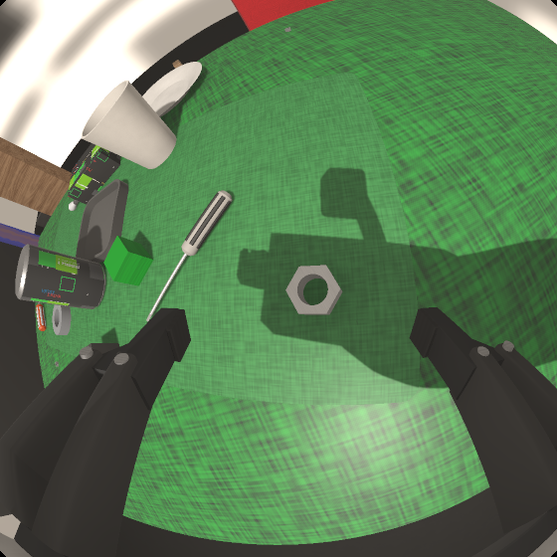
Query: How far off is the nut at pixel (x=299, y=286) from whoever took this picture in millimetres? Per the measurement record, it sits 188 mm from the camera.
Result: 188
